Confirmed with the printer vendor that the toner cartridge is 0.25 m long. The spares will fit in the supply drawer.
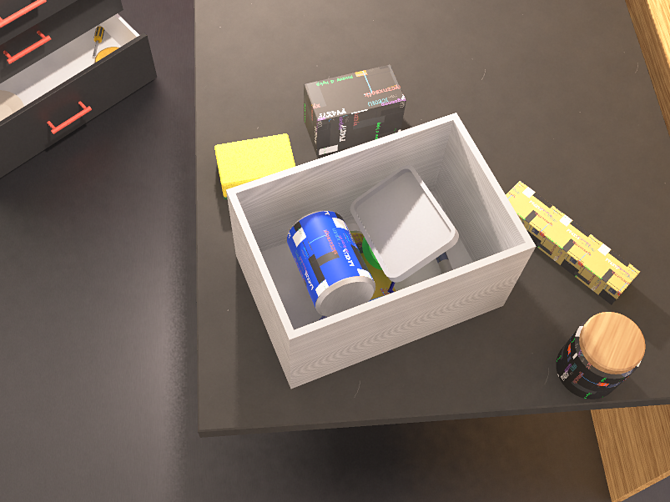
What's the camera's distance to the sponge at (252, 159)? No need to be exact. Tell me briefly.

Looks like 1.13 m.

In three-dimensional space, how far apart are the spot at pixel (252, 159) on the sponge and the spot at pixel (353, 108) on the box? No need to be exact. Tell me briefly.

Estimated: 0.15 m.

